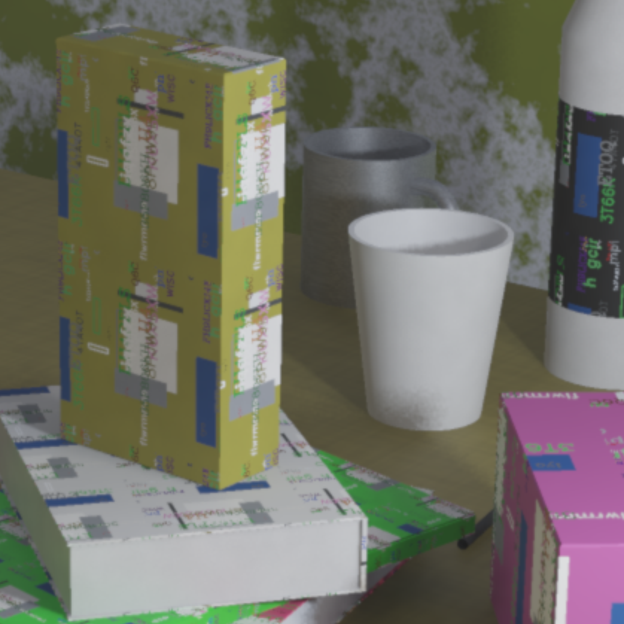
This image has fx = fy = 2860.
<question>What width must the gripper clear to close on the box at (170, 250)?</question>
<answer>9.9 cm</answer>
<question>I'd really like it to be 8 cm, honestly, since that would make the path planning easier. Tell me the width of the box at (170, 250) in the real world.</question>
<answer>9.9 cm</answer>
